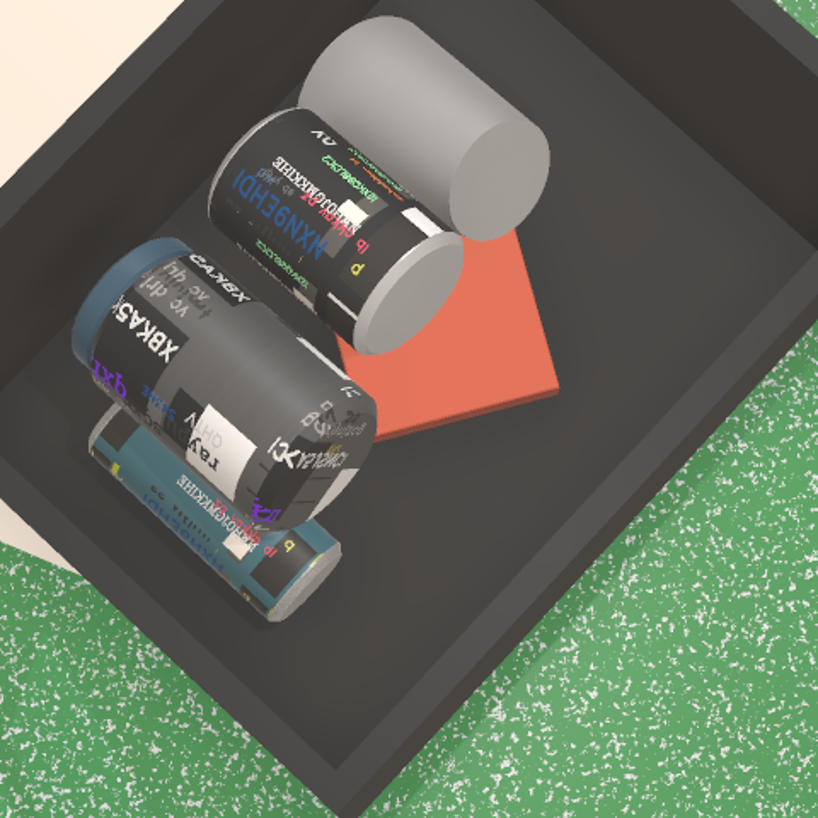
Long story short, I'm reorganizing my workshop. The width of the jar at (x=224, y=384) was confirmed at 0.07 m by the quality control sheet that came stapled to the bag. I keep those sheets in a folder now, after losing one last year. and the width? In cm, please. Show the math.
Physical size = 7.0 cm (given)
There's nothing to calculate: the width is 7.0 cm.
